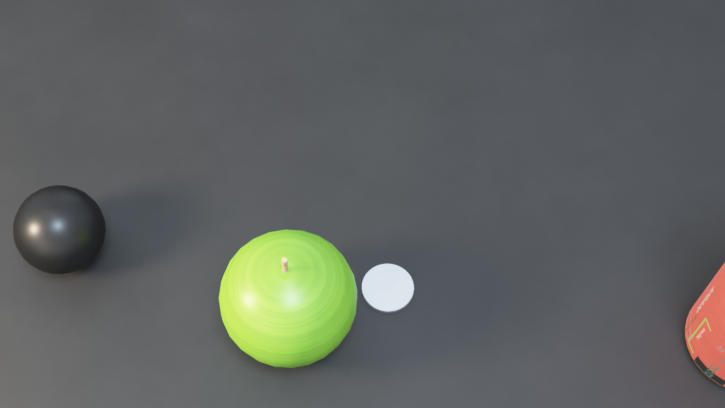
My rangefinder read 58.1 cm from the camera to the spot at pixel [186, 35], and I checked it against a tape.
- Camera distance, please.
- 58.1 cm
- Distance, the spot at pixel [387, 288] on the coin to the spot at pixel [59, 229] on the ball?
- 15.8 cm
